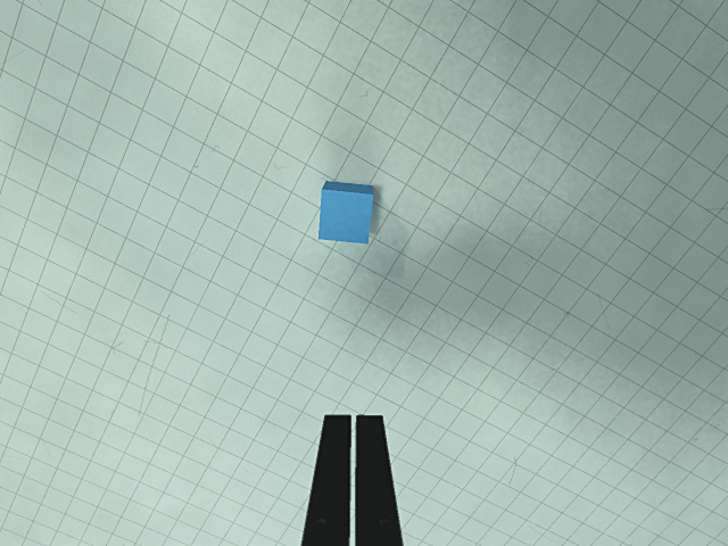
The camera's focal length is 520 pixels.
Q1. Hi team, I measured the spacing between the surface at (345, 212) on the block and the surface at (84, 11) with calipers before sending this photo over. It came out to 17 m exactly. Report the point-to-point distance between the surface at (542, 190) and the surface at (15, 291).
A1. Looks like 33 centimeters.

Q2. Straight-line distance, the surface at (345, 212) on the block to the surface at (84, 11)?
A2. 17 m can't be right. It looks like about 17.3 centimeters.

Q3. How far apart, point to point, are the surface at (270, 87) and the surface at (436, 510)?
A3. Just about 31.1 centimeters.

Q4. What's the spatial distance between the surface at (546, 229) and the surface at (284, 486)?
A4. About 25.4 centimeters, straight-line.

